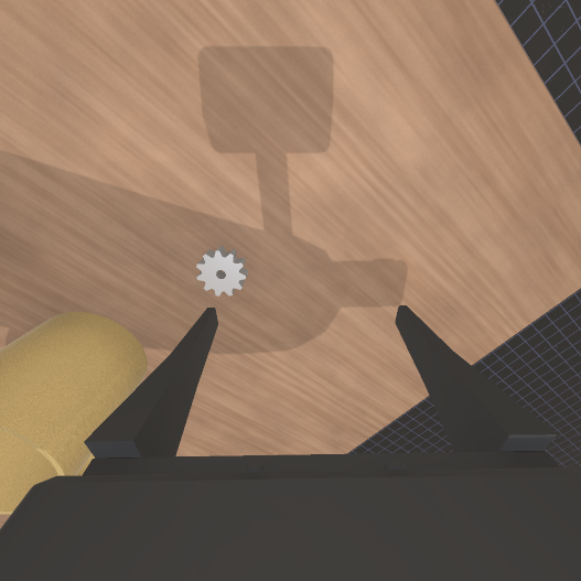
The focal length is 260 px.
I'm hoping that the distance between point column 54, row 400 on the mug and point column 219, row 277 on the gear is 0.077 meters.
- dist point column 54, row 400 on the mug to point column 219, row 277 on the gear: 0.107 meters
